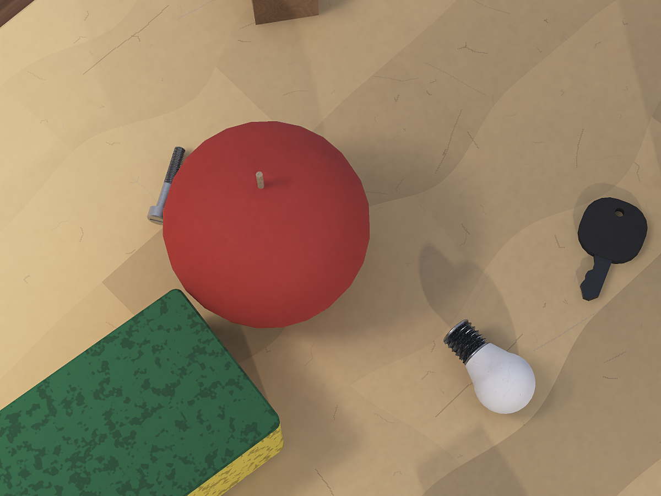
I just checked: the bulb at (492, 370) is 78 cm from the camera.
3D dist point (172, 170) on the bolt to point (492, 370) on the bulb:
21.5 cm.
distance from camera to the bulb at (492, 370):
78 cm.
